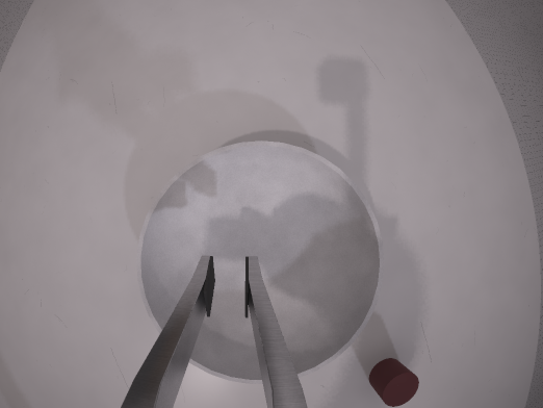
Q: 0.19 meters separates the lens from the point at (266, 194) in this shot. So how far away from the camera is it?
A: The range from the camera to the point at (266, 194) is 0.19 meters.
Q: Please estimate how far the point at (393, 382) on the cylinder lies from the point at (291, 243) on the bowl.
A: A straight line from the point at (393, 382) on the cylinder to the point at (291, 243) on the bowl would be 0.126 meters long.
